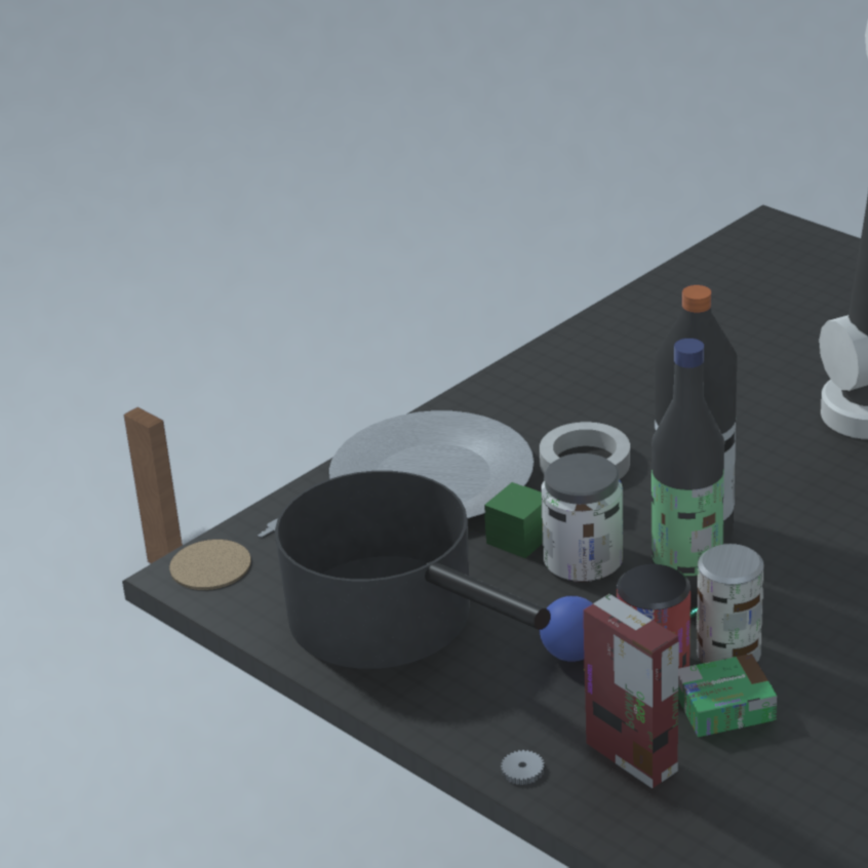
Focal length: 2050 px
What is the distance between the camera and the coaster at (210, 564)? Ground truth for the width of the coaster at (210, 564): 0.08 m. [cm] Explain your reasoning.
Physical size = 8.0 cm (from the question)
Edges: (170, 564), (249, 564)
Apparent size = 249 - 170 = 79 px
Distance from the camera = focal length * physical size / apparent size = 2050 * 8.0 / 79 = 207.6 cm
